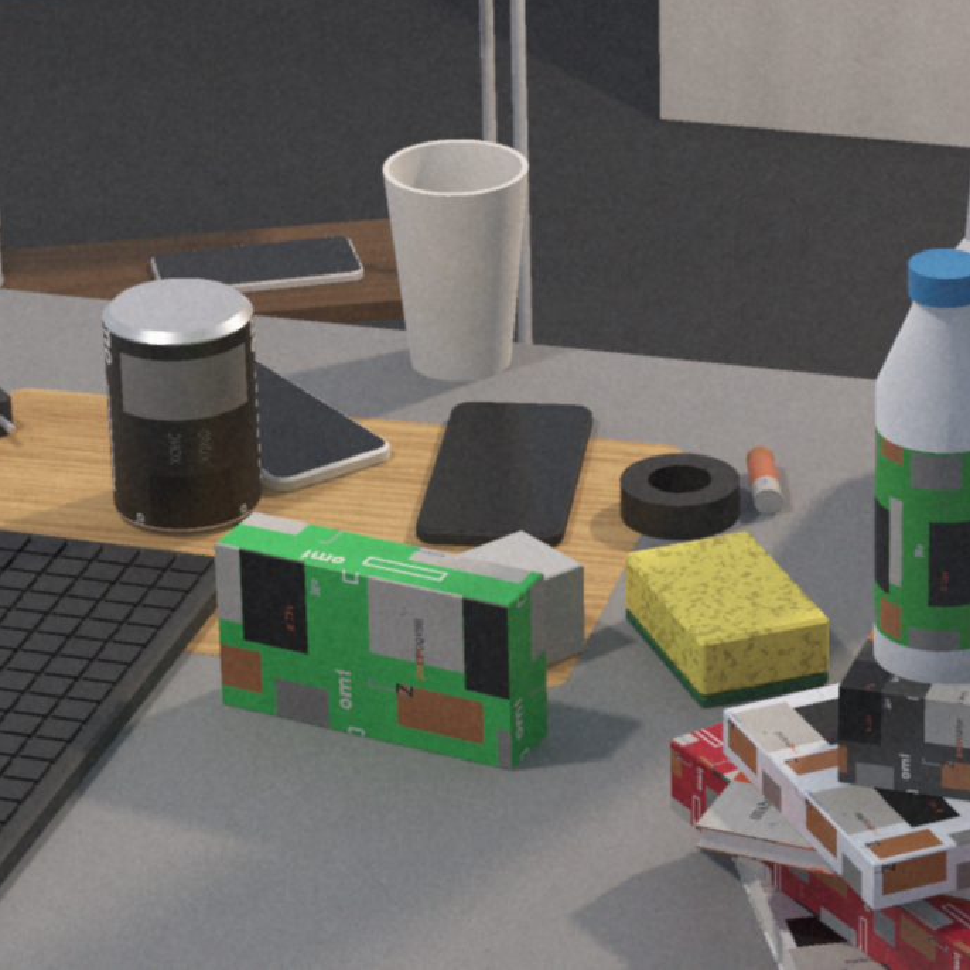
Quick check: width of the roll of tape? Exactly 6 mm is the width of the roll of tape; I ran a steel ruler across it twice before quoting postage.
I think there's been a mix-up: it looks like 6 cm, not 6 mm.
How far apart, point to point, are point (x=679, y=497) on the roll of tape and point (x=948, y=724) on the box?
45 cm
